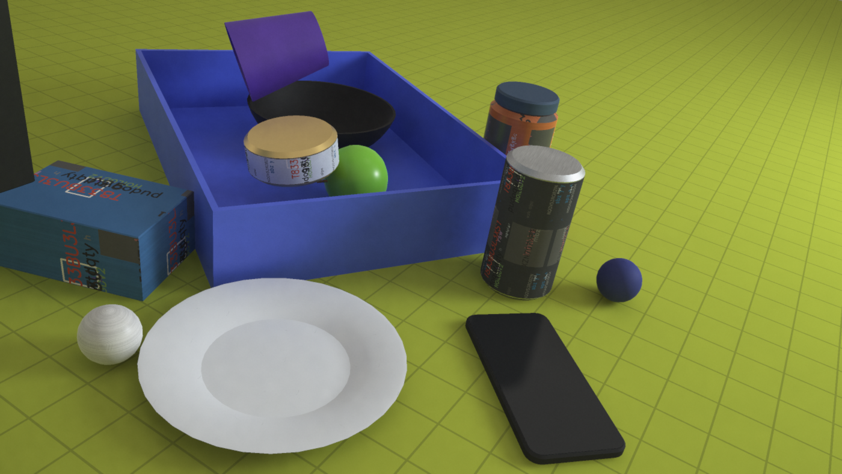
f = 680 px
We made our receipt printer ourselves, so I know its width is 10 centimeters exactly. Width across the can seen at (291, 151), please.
Approximately 8.1 centimeters.
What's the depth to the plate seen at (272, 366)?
Approximately 47.1 centimeters.
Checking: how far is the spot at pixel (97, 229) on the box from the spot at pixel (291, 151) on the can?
Approximately 17.2 centimeters.
